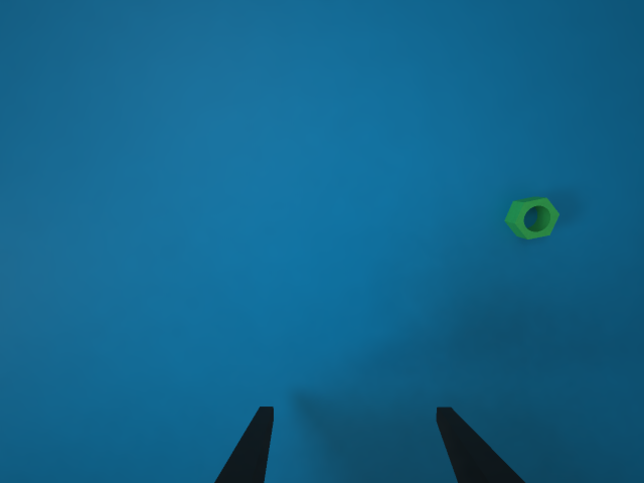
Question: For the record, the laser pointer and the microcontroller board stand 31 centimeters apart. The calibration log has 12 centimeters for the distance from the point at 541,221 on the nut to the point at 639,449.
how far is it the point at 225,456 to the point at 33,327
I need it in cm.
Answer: 10.1 centimeters

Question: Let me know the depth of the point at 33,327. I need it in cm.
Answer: 13.9 centimeters

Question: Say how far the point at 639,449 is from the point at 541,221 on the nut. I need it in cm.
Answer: 12 centimeters

